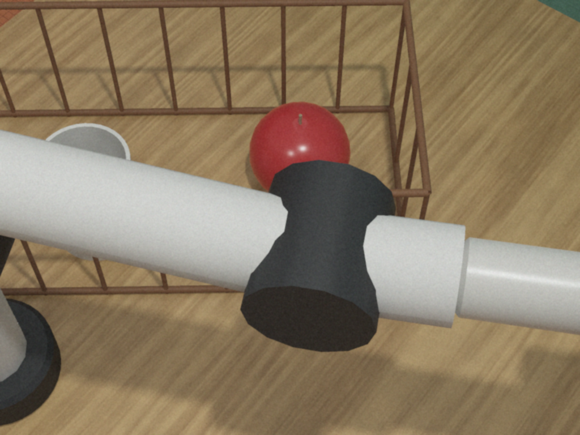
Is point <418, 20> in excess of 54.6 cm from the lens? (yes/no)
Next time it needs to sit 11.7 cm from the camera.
yes
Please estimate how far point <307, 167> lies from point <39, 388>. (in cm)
About 31 cm.
